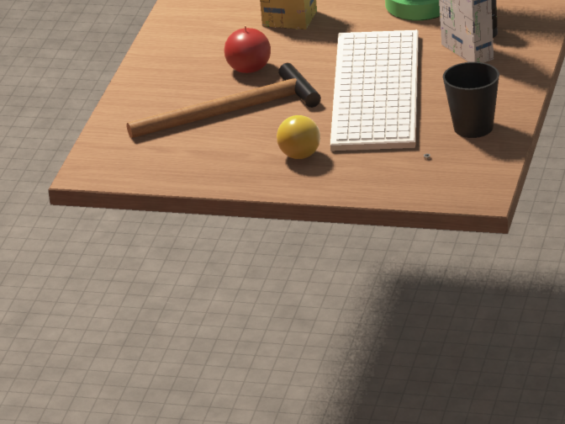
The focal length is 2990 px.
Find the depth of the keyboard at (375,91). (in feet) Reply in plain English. Estimated at 15.4 ft.
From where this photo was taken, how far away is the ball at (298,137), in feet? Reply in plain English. The ball at (298,137) sits about 14.8 ft away.
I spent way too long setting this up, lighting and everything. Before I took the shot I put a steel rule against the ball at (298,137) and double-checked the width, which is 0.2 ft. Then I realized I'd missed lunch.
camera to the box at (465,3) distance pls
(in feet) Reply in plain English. 14.6 ft from the camera.
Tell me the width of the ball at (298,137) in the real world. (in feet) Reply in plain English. 0.2 ft wide.
